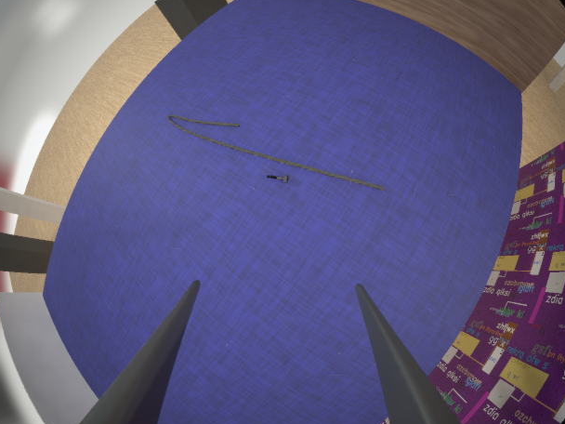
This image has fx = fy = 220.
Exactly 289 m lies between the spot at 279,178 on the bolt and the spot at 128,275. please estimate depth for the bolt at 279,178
Approximately 267 millimetres
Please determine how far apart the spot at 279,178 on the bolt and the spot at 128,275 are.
It looks closer to 289 millimetres, so I'd double-check that 289 m.
